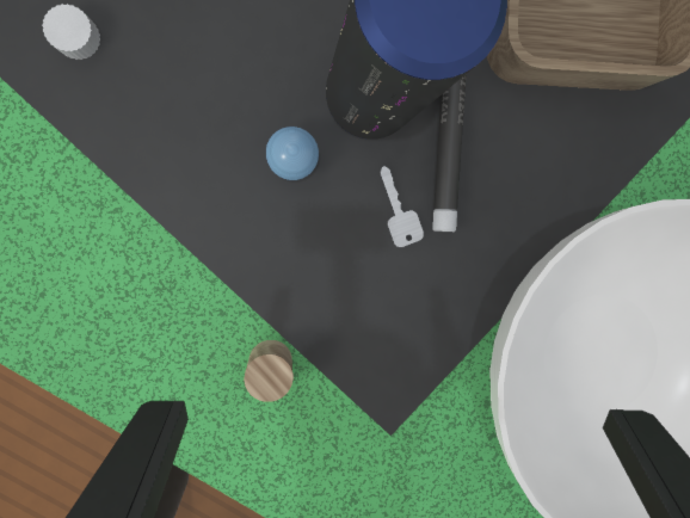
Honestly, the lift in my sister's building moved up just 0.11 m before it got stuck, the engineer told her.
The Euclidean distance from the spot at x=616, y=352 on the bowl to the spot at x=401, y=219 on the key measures 0.165 m.
